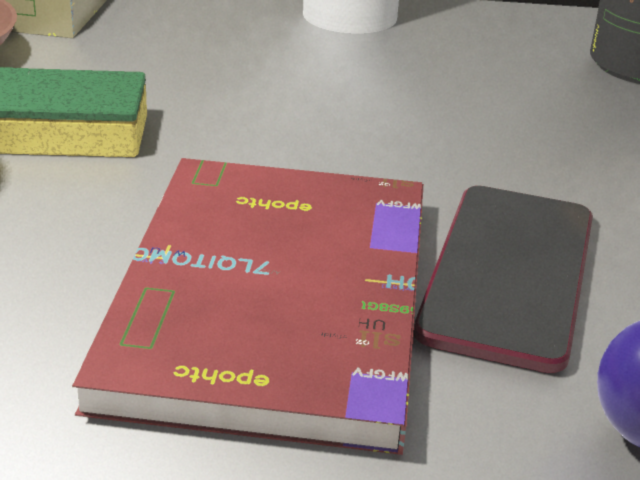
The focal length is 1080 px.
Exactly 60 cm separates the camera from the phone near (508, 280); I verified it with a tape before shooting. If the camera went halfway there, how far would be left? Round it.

Going by the figure you gave, it's 30 cm.

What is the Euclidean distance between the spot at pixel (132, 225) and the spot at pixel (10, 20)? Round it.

It comes to 27 cm.

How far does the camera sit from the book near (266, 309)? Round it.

The depth is 55 cm.

